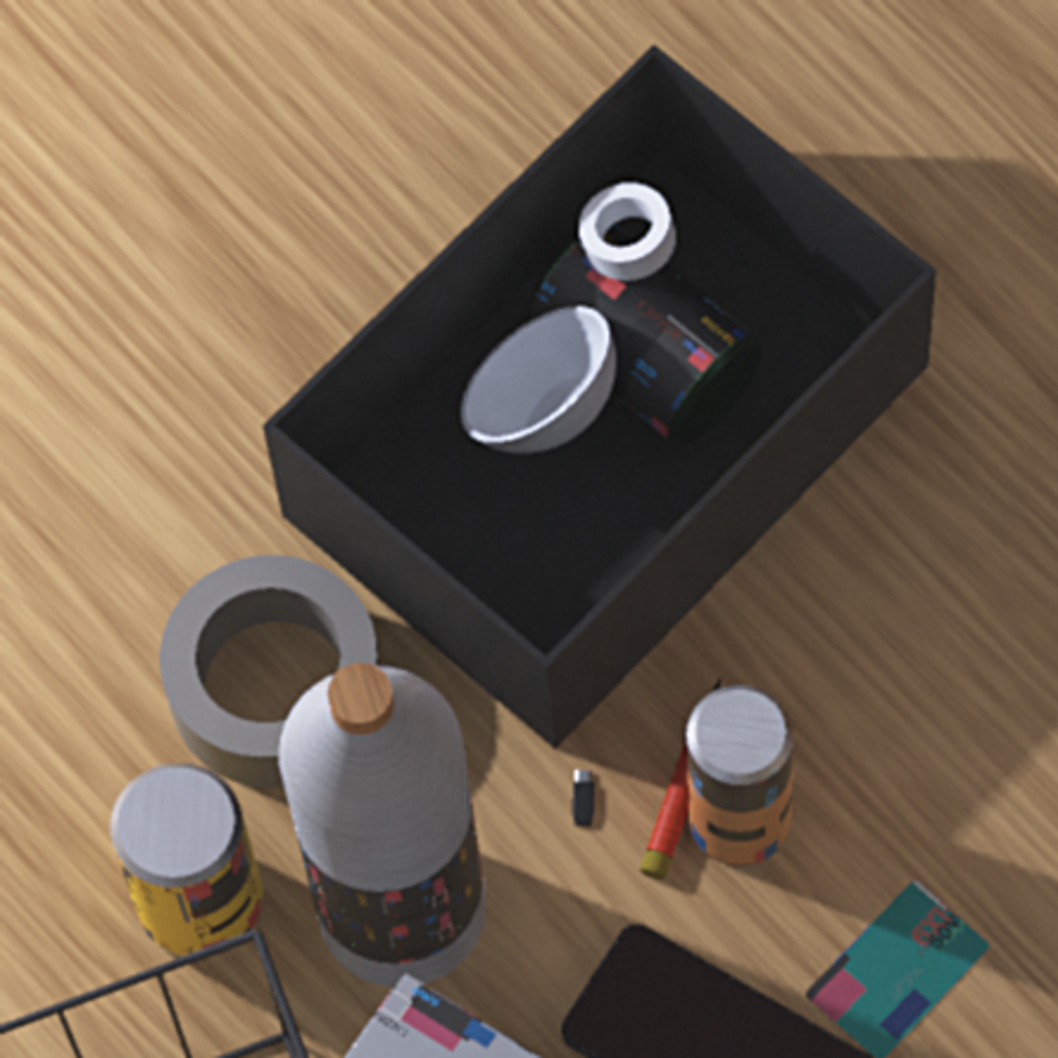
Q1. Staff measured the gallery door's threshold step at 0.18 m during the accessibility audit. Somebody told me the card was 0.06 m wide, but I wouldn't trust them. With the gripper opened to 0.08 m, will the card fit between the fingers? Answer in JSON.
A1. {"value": true}

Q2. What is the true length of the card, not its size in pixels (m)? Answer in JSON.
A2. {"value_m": 0.08}

